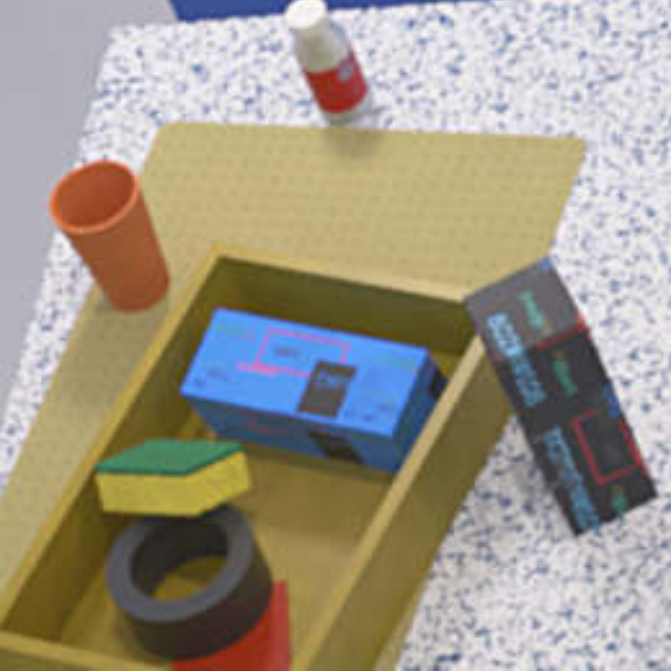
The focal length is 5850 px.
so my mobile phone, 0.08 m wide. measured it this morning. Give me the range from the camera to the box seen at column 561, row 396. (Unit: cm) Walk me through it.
Physical size ≈ 7.0 cm
Edge pixels: (515, 417), (607, 376)
Apparent size = √((607 − 515)² + (417 − 376)²) = 101 px
Distance from the camera = focal length × physical size / apparent size = 5850 × 7.0 / 101 = 405.4 cm
